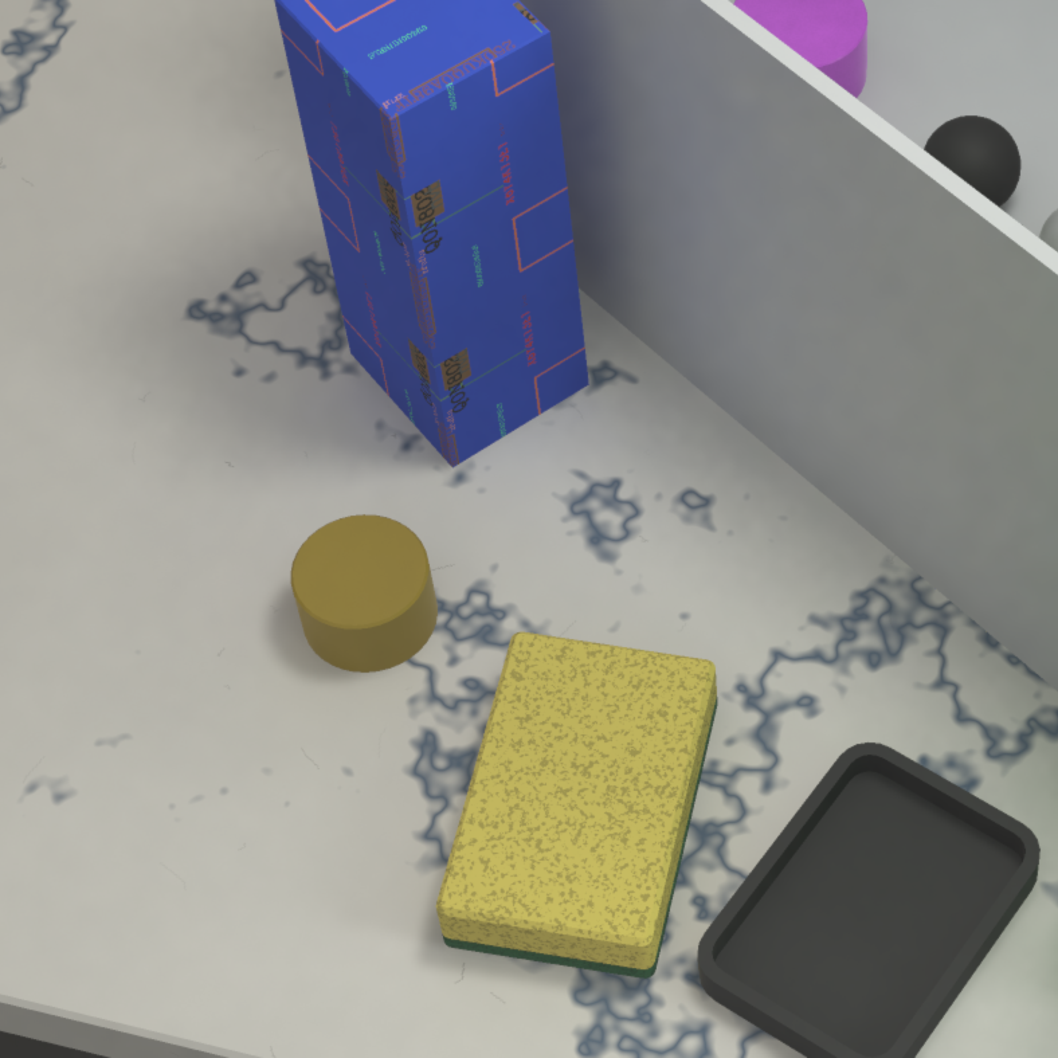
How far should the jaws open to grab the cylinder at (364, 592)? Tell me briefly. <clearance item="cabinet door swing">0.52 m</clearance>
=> Approximately 0.048 m.
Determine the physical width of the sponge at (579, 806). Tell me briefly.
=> It's about 0.076 m across.
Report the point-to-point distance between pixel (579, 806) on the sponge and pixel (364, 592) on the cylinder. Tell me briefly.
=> Around 0.116 m, point to point.
